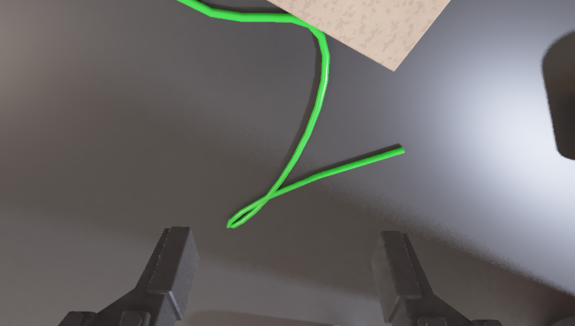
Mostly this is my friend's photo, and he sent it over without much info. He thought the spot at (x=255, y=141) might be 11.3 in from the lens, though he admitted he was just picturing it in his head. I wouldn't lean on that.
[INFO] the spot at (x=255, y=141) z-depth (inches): 7.6
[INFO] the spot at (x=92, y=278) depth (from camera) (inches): 11.9
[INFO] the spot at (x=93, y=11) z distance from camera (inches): 5.7
